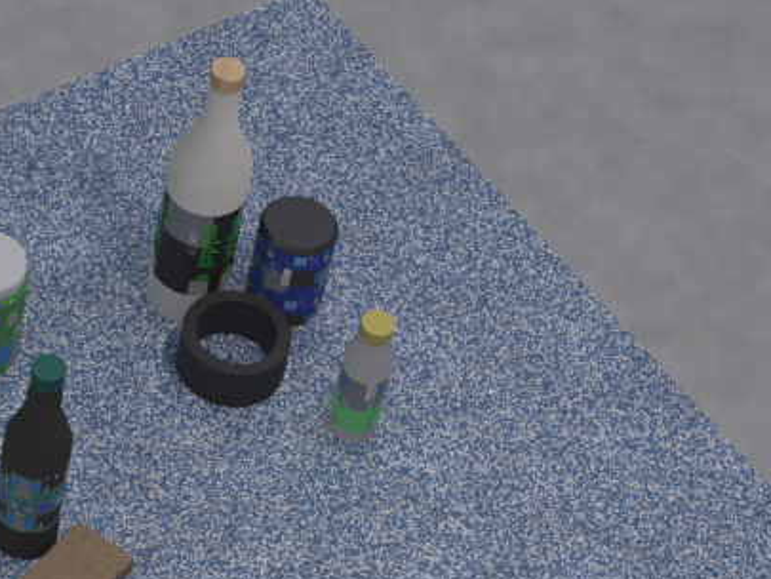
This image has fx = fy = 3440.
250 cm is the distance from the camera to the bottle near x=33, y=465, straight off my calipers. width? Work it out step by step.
Distance = 250.0 cm, as given
Endpoints: (3, 451), (68, 461)
Apparent span = sqrt((68 - 3)^2 + (461 - 451)^2) = 66 px
True span = distance * apparent span / focal length = 250.0 * 66 / 3440 = 4.8 cm
